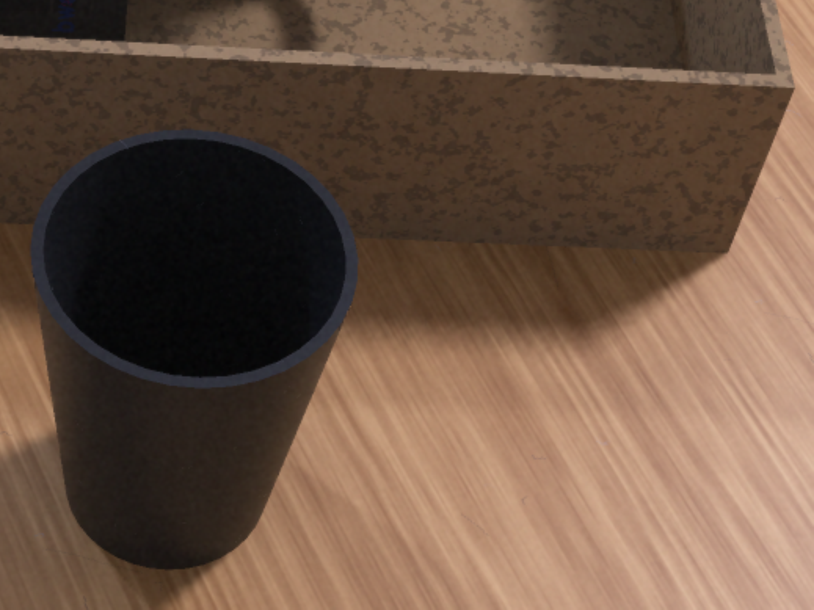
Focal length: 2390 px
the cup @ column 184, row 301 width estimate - 8 cm.
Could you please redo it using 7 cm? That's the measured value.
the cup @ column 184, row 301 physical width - 7 cm.
